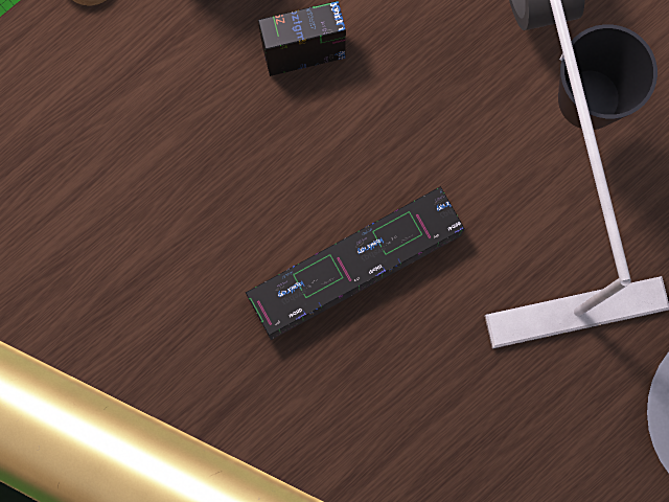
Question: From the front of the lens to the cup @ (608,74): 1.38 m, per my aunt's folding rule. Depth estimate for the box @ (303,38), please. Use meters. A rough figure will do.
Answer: About 1.43 m.

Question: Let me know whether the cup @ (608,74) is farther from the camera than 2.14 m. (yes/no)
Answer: No.

